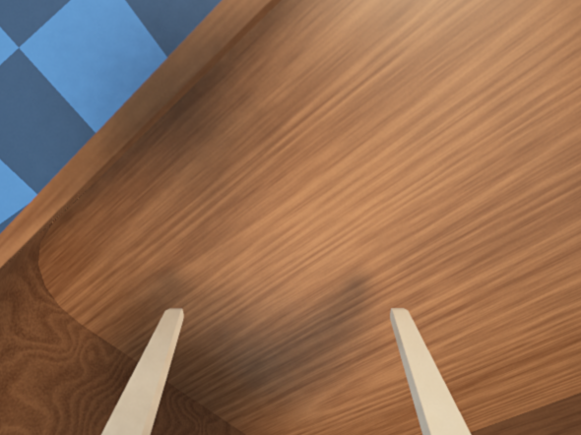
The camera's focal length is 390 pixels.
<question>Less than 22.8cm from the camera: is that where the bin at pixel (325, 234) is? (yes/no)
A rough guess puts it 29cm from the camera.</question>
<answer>yes</answer>
